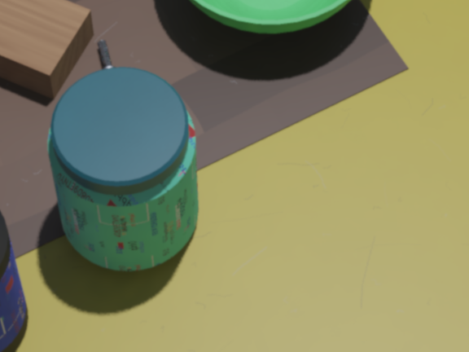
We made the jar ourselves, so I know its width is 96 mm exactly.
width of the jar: 96 mm
